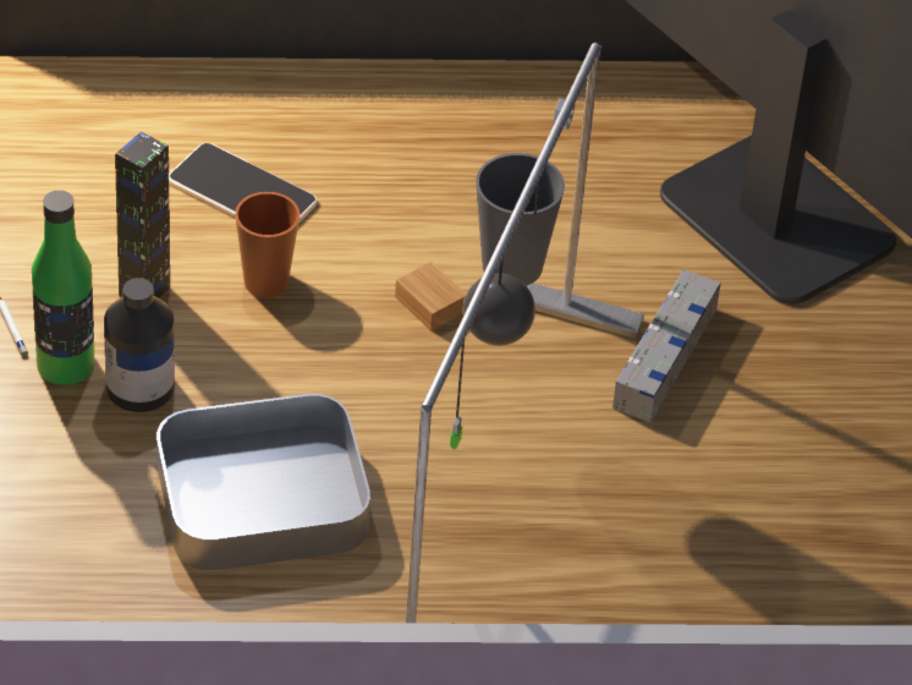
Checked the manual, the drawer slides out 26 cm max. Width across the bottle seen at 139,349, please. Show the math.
Depth ≈ 313.0 cm
Edges: (104, 344), (174, 344)
Size in pixels = 174 - 104 = 70 px
Focal length ≈ 3160 px
Actual size = depth * size in pixels / focal length = 313.0 * 70 / 3160 = 6.9 cm
